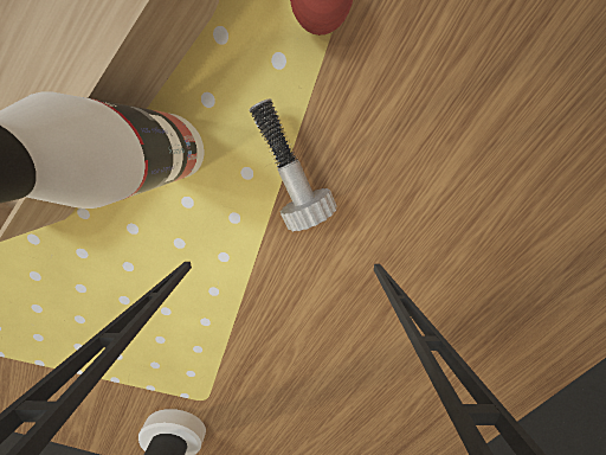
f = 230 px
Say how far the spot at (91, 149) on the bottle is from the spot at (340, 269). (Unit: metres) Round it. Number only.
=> 0.22
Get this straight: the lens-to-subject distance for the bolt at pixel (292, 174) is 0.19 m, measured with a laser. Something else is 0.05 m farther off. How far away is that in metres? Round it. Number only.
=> 0.24
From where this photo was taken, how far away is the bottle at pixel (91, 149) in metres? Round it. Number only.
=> 0.11
